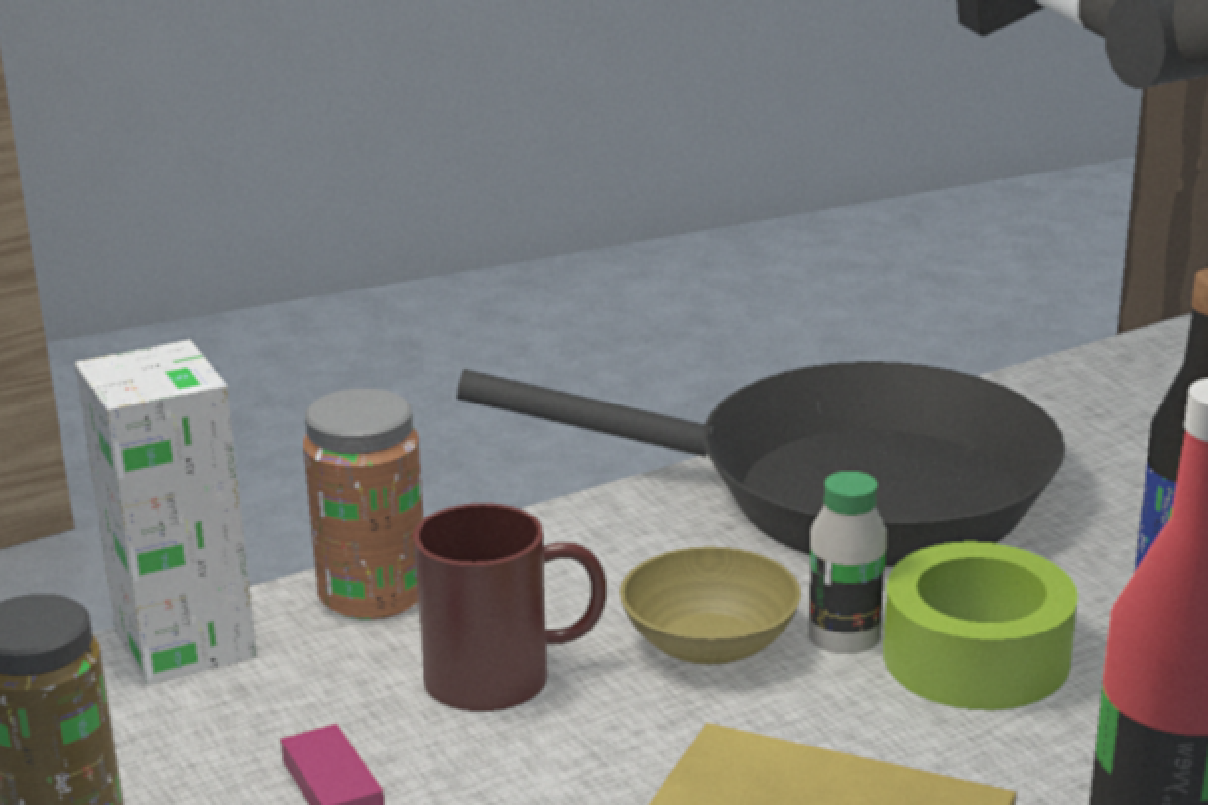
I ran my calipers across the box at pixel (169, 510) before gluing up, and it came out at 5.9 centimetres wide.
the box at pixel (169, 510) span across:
5.9 centimetres
